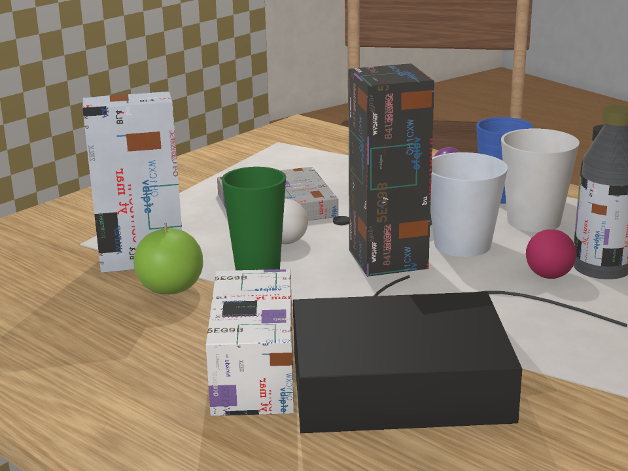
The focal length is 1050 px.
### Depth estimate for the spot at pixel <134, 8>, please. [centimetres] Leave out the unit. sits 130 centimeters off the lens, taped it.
130

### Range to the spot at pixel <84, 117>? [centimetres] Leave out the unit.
95.5

